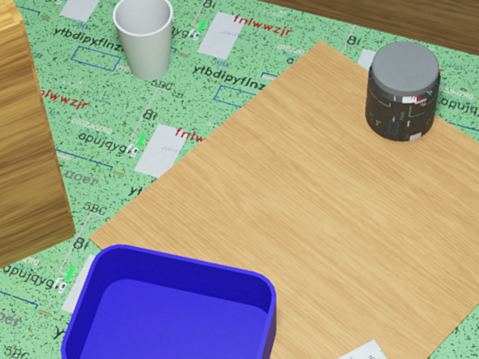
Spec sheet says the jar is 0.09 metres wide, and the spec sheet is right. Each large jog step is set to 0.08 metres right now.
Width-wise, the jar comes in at 0.09 metres.
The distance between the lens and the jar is 1.49 metres.
